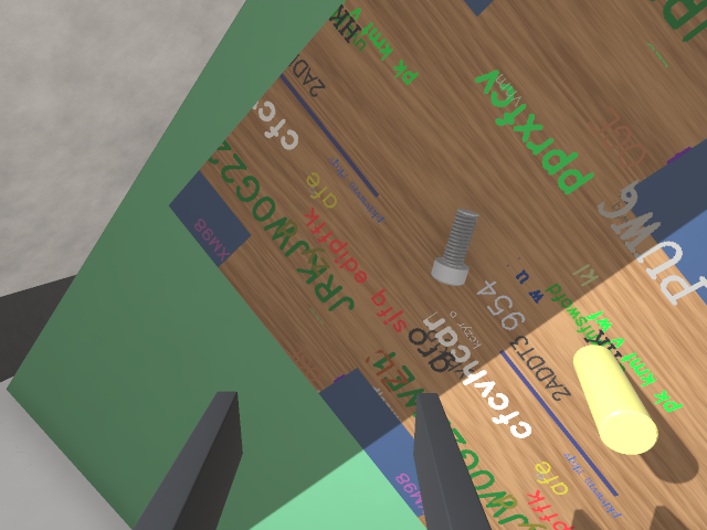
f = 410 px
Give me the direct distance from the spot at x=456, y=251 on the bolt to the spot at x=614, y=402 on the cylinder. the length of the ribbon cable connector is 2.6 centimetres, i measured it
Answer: 12.7 centimetres
